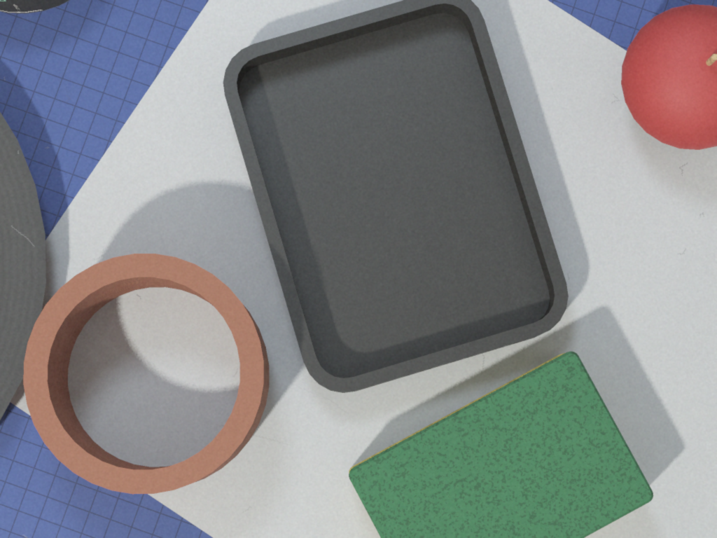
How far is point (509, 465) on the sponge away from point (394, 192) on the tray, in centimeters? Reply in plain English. The direct distance between point (509, 465) on the sponge and point (394, 192) on the tray works out to 12.7 centimeters.
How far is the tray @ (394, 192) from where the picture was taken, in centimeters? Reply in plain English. The camera sees the tray @ (394, 192) at a depth of 69.5 centimeters.
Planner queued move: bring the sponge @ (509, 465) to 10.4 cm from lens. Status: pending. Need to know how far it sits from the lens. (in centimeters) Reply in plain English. In camera coordinates, the sponge @ (509, 465) has a depth of 65.7 centimeters.
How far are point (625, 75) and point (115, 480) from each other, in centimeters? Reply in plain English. The segment joining point (625, 75) and point (115, 480) has a length of 26.3 centimeters.
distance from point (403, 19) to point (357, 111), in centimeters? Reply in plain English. Straight-line distance, point (403, 19) to point (357, 111): 4.4 centimeters.
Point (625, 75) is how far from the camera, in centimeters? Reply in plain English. In camera coordinates, point (625, 75) has a depth of 67.1 centimeters.
